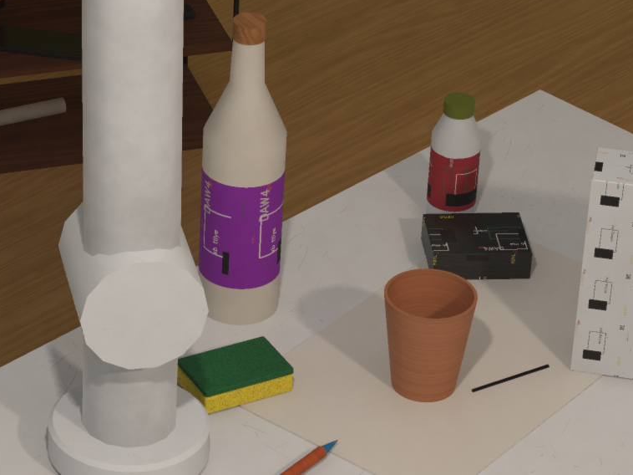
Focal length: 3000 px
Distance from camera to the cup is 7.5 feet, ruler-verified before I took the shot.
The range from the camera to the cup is 7.5 feet.
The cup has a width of 0.2 feet.
